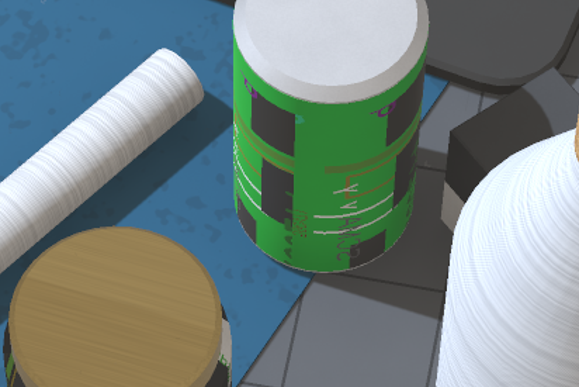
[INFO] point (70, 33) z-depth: 120.8 centimetres
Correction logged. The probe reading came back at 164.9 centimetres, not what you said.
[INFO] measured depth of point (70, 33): 164.9 centimetres
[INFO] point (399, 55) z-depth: 144.4 centimetres
